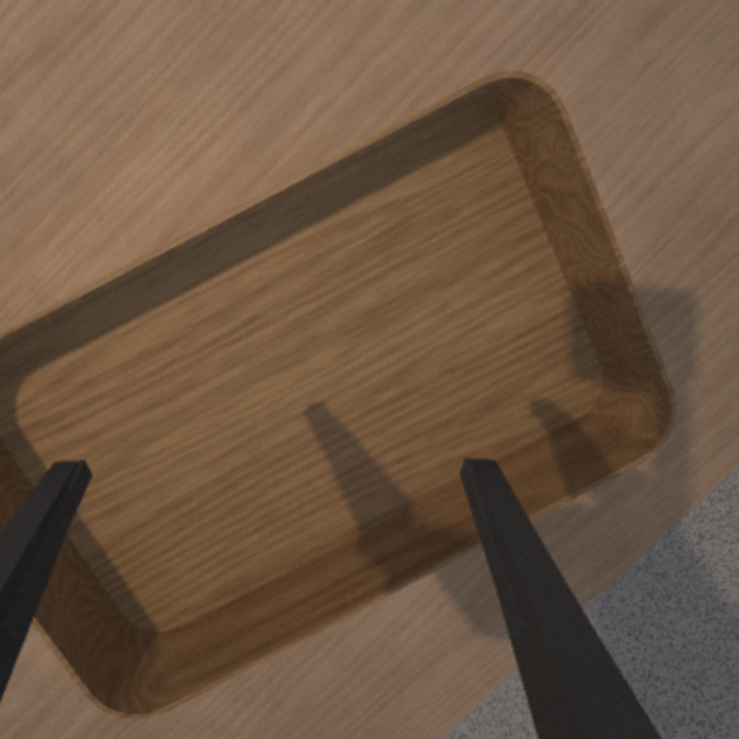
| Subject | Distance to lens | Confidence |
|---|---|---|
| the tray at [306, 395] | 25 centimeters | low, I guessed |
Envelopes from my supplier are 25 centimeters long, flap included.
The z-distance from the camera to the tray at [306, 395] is 24 centimeters.
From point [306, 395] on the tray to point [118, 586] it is 15 centimeters.
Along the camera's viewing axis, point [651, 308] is 28 centimeters out.
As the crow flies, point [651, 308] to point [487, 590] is 20 centimeters.
